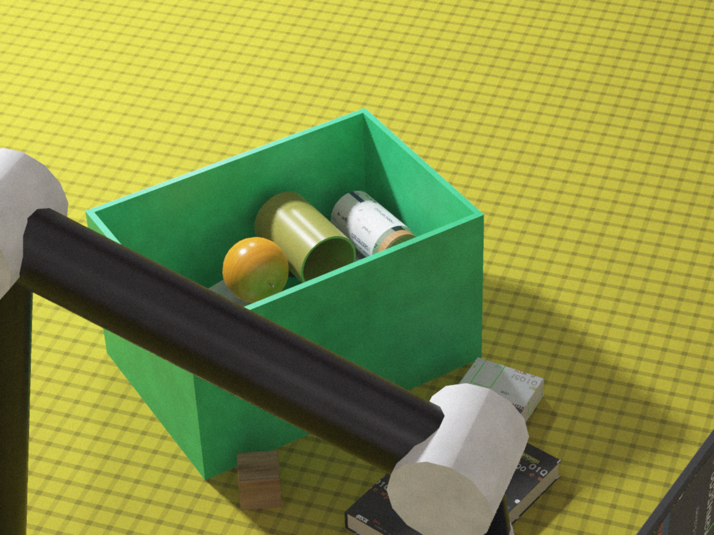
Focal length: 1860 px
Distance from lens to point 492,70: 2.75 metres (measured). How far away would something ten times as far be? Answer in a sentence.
That would be 27.5 metres.
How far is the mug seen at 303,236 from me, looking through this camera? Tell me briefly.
Depth: 2.19 metres.
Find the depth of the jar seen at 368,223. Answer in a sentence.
It's 2.24 metres away.
